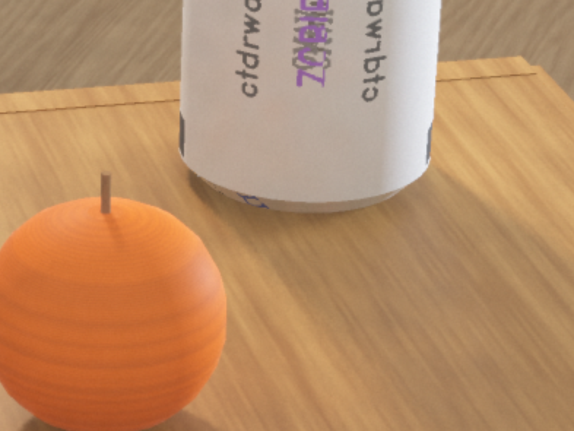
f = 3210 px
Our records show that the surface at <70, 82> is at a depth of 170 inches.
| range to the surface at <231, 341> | 37.7 inches |
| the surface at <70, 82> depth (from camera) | 170 inches |
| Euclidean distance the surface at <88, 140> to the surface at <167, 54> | 131.5 inches |
